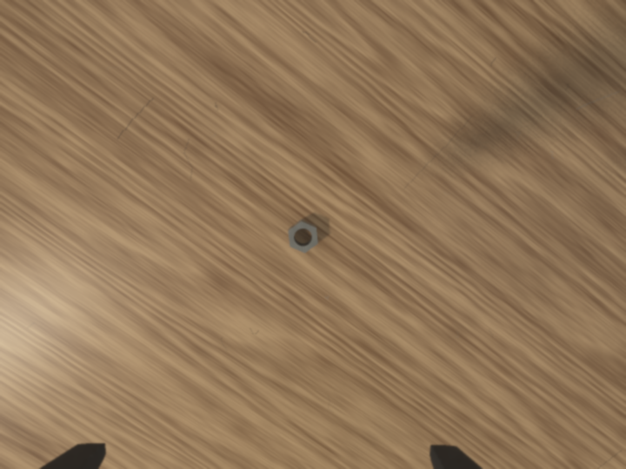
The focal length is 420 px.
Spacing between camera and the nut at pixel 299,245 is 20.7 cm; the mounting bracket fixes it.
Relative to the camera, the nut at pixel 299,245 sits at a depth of 20.7 cm.
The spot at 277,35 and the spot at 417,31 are 6.5 cm apart.
